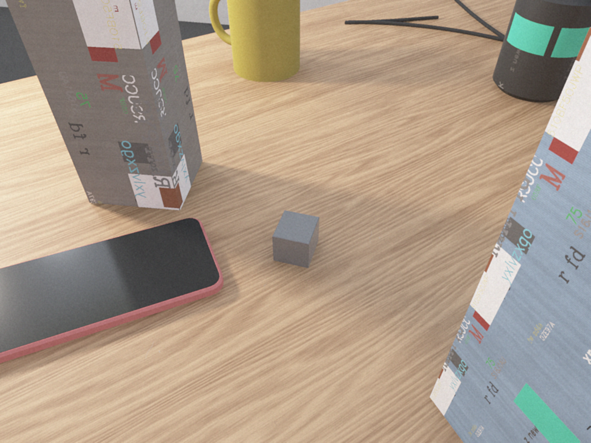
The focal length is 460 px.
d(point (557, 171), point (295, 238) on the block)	19 cm
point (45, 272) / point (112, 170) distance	9 cm
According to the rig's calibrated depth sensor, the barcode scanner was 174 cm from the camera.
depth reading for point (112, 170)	34 cm
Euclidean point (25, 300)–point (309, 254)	18 cm
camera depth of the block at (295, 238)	30 cm
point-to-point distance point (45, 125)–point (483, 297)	44 cm
